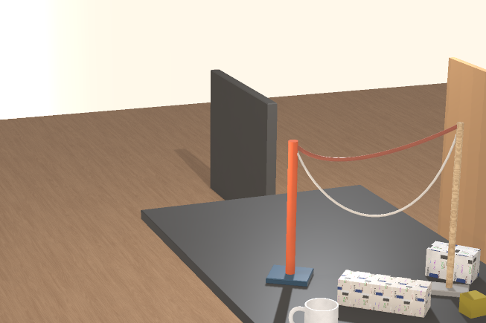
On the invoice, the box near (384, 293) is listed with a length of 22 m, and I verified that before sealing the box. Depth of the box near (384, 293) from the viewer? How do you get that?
22 m can't be right, so I'll go by the picture.
Real span: about 22.5 cm
Edge pixels: (337, 286), (430, 300)
Span in the image = sqrt((430 - 337)^2 + (300 - 286)^2) = 94 px
Focal length: about 1260 px
Distance from the camera = focal length * real span / span in the image = 1260 * 22.5 / 94 = 301.6 cm
